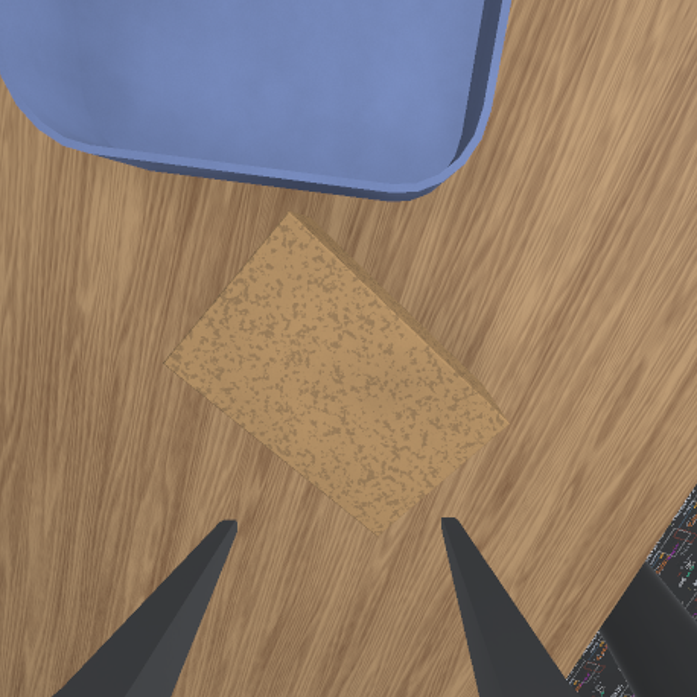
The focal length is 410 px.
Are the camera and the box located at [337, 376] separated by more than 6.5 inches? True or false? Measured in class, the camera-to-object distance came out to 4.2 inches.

False

